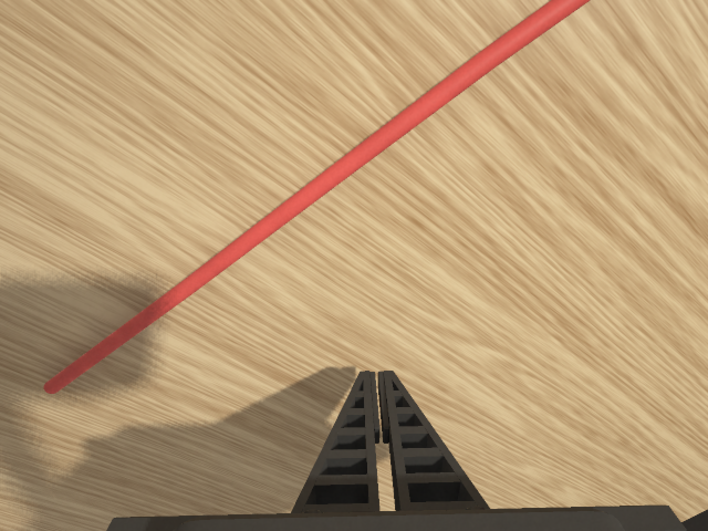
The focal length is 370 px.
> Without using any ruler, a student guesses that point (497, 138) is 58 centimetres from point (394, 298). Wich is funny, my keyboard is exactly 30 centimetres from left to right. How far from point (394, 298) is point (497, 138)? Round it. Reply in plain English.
Around 6 centimetres, point to point.
